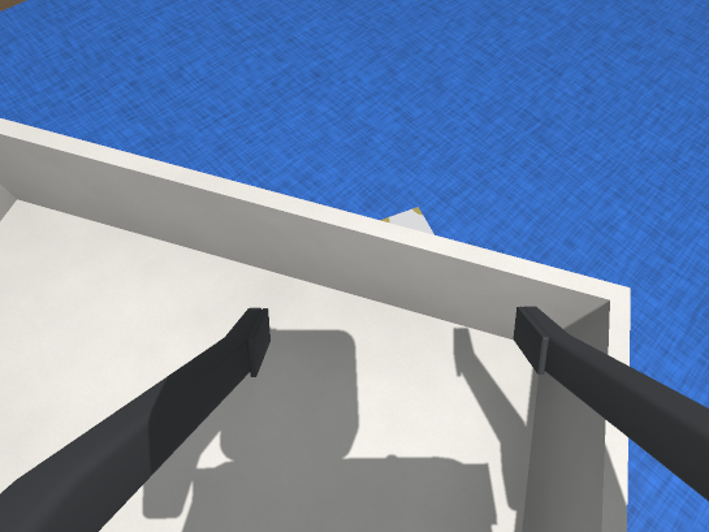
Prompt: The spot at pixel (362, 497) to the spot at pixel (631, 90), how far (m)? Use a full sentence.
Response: The 3D distance between the spot at pixel (362, 497) and the spot at pixel (631, 90) comes to 0.28 m.

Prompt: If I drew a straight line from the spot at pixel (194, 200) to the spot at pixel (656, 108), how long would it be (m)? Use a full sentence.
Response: A straight line from the spot at pixel (194, 200) to the spot at pixel (656, 108) would be 0.28 m long.

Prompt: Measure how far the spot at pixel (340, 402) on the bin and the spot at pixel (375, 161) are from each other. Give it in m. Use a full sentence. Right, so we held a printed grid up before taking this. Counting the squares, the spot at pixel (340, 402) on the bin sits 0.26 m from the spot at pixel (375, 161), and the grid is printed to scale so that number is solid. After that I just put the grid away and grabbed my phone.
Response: The distance from the spot at pixel (340, 402) on the bin to the spot at pixel (375, 161) is 0.26 m.

